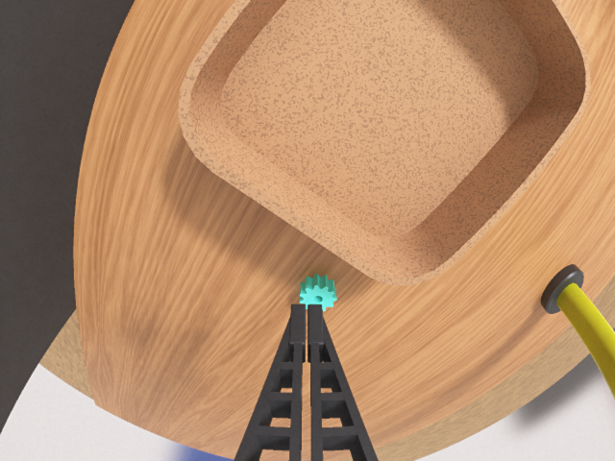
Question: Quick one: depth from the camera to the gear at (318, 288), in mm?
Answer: 266 mm.

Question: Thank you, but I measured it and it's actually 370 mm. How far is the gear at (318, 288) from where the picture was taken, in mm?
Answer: 370 mm.

